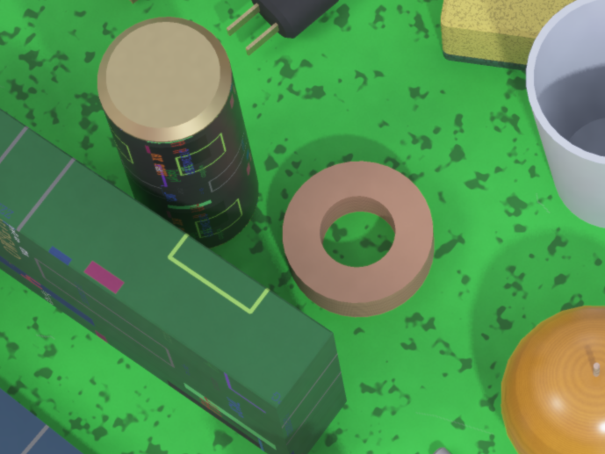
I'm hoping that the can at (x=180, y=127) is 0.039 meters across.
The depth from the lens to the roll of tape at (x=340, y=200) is 1.29 meters.
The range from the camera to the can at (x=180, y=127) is 1.184 meters.
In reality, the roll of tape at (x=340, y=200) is 0.063 meters wide.
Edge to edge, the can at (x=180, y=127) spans 0.052 meters.
